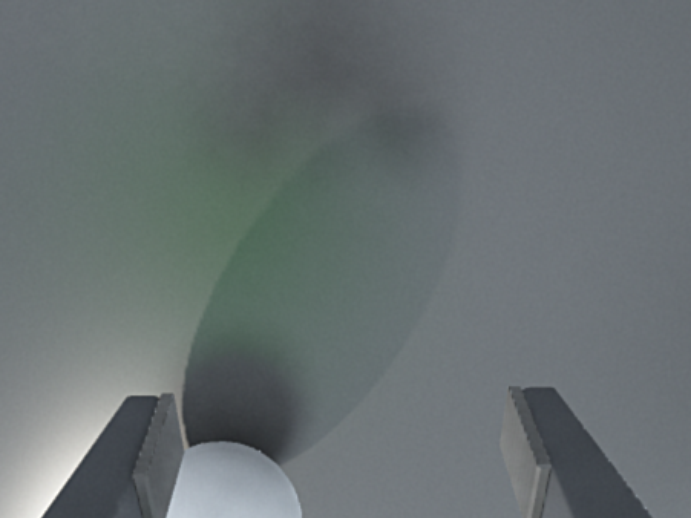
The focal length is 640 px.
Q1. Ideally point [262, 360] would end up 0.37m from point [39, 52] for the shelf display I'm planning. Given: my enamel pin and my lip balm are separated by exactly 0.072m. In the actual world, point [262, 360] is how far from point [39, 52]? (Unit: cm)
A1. 10.9 centimeters.

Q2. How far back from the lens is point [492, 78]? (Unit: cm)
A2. 16.6 centimeters.

